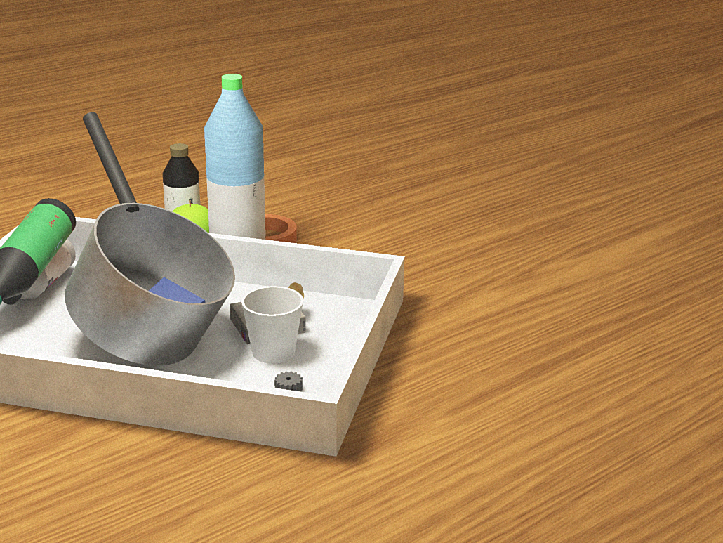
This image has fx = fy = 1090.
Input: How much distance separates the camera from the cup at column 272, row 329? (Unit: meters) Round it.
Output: Approx. 1.4 m.
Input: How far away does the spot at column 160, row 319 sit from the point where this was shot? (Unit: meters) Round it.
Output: Approx. 1.4 m.
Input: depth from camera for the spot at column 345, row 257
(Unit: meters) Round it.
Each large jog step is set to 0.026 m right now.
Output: Approx. 1.6 m.
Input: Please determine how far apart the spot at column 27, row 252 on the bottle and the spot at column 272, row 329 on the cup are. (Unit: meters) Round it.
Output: Approx. 0.4 m.
